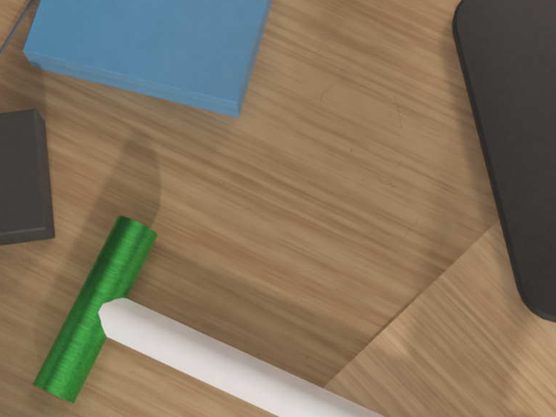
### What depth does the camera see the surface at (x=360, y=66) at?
27.2 inches

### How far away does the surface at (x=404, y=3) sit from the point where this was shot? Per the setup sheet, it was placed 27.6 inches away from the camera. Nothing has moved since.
27.6 inches

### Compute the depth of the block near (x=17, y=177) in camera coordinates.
25.5 inches

